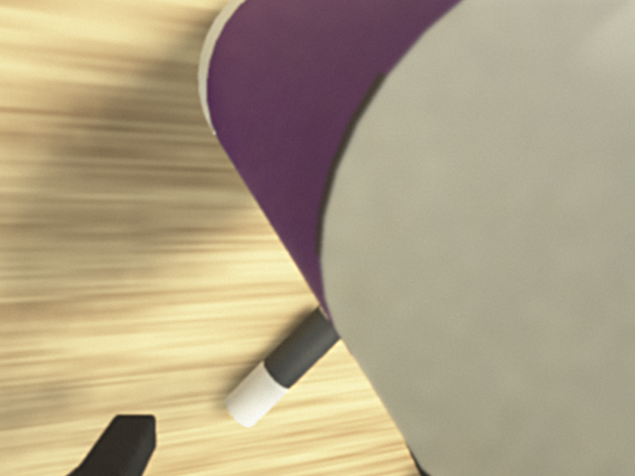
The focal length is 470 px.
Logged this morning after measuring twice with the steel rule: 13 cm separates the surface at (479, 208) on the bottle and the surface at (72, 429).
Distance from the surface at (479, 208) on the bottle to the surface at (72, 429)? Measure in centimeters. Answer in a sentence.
The 3D distance between the surface at (479, 208) on the bottle and the surface at (72, 429) comes to 13 cm.

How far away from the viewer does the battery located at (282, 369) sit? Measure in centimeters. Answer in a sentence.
The camera is separated from the battery located at (282, 369) by 12.1 cm.

